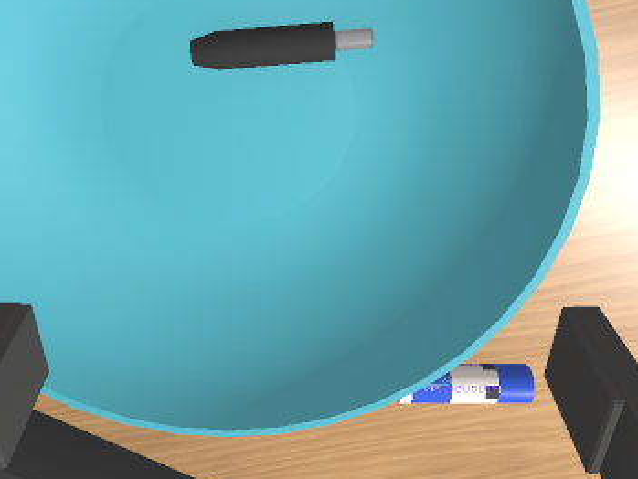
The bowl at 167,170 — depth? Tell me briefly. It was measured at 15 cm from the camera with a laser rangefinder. Depth: 15 cm.
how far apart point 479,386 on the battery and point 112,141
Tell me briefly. Straight line: 11.8 cm.
